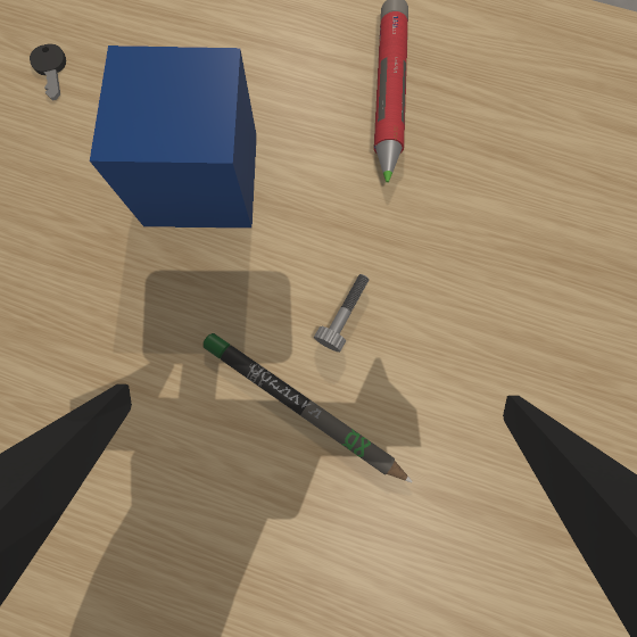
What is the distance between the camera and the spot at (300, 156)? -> 23.6cm
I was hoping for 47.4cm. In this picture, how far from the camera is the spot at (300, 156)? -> 23.6cm
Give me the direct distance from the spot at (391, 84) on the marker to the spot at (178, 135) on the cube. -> 12.3cm
